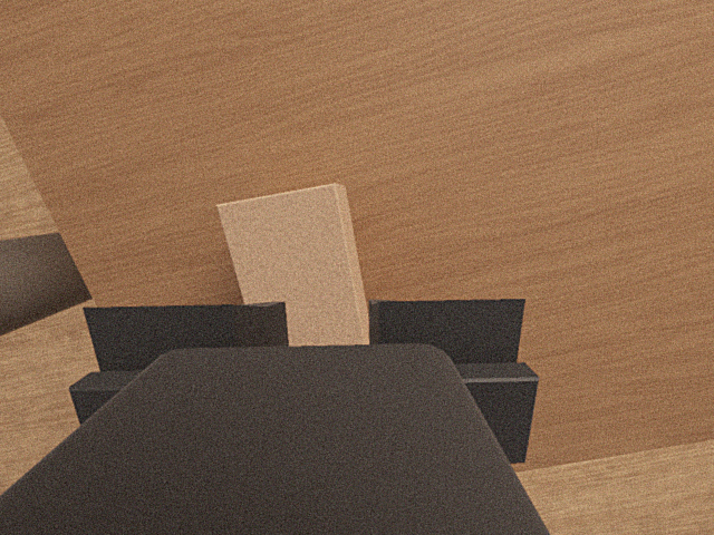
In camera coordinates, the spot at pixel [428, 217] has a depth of 0.217 meters.
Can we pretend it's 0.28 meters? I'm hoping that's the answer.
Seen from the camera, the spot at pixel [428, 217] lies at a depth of 0.217 meters.
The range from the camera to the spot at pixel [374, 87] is 0.196 meters.
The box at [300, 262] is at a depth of 0.147 meters.
